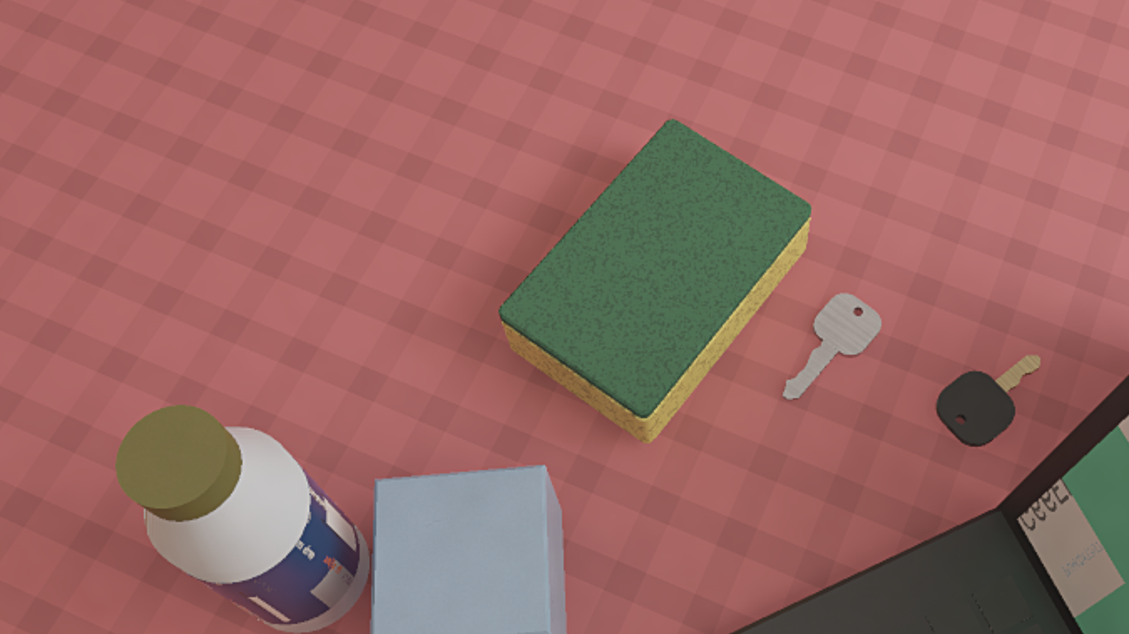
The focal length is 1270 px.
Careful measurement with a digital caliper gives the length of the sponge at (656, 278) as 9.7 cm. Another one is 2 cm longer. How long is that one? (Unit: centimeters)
11.7
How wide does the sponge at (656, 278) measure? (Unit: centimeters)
6.5
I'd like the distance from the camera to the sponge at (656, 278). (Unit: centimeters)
41.3
